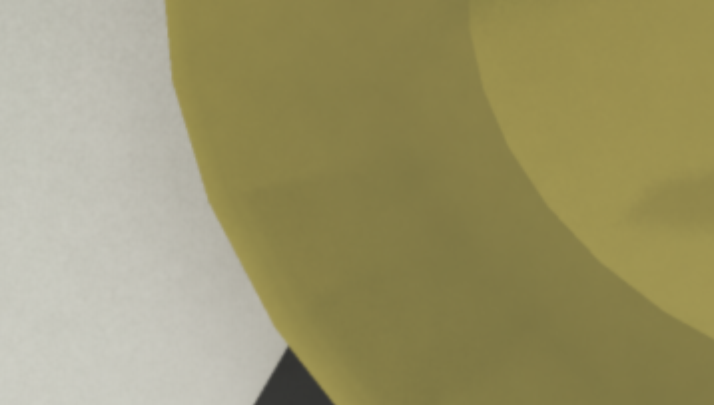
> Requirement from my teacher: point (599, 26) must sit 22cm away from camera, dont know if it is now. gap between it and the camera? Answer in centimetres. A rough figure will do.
18cm.
